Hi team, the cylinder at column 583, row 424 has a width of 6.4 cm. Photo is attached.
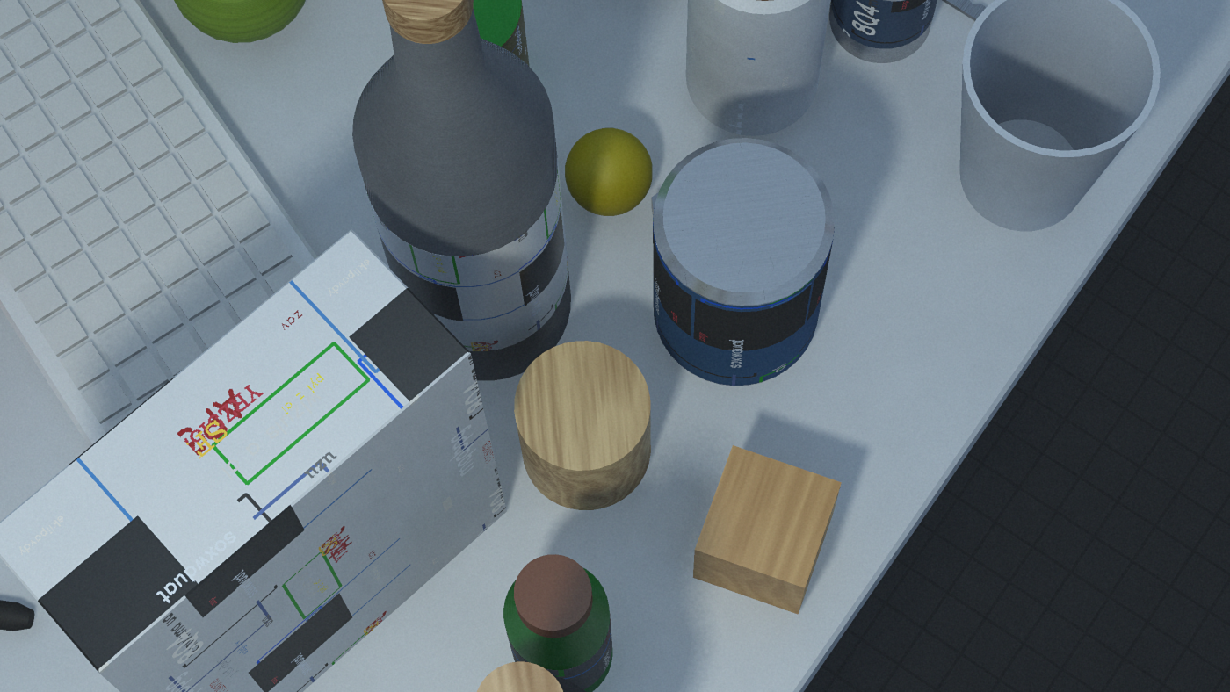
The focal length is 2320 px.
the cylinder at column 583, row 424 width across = 6.4 cm
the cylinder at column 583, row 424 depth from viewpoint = 111 cm
